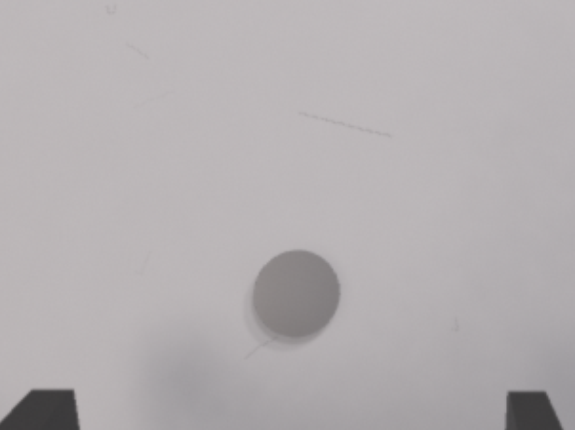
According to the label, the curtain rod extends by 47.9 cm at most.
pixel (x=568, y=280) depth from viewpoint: 19.6 cm
